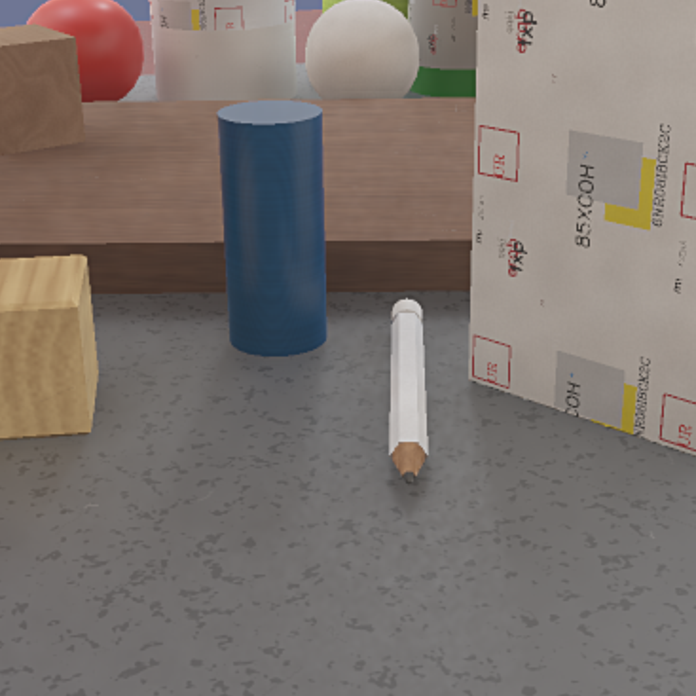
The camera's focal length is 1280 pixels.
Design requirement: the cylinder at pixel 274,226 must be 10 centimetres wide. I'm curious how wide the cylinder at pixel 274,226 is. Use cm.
3

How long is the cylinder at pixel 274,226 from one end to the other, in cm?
7

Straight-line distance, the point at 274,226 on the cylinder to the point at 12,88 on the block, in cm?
20

